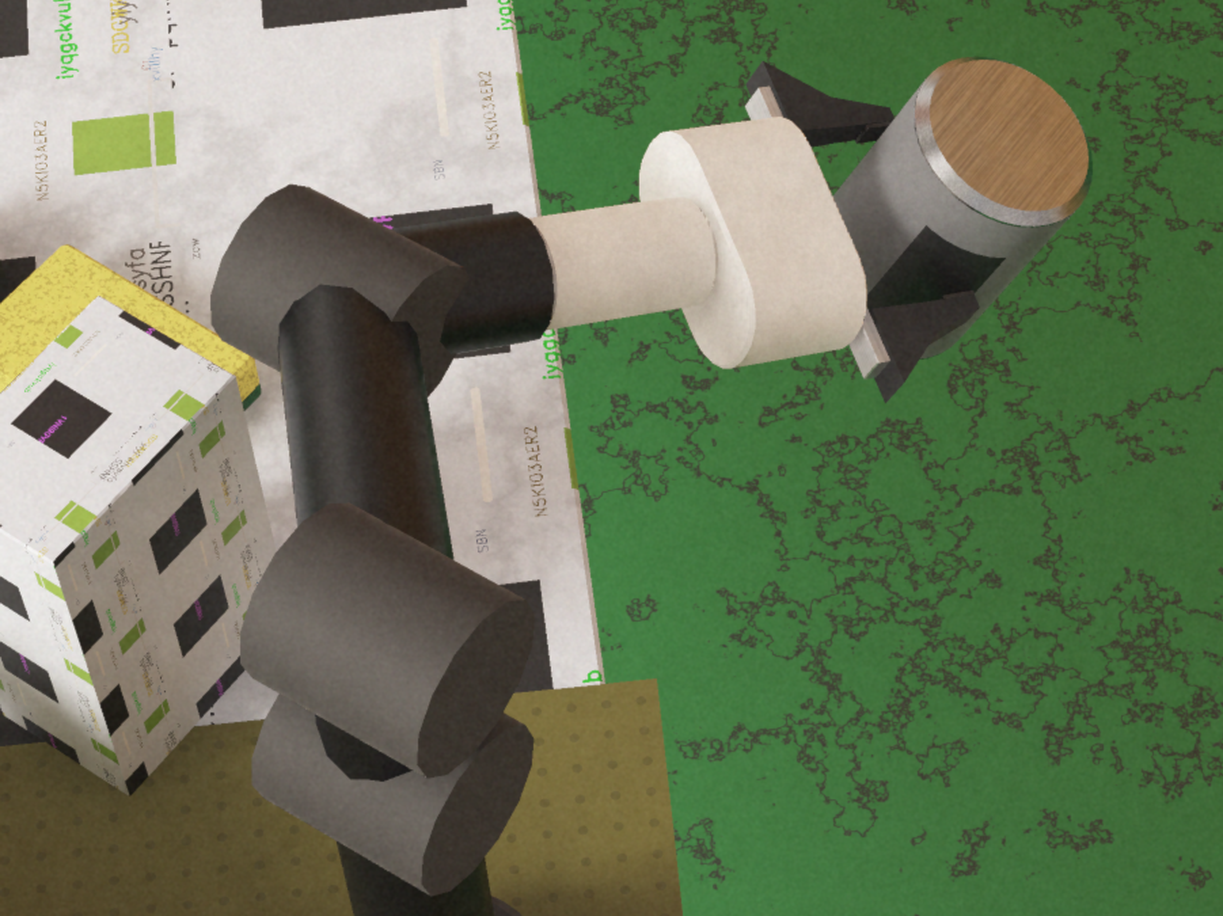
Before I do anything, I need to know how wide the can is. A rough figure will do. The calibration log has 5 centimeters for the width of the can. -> 5 centimeters
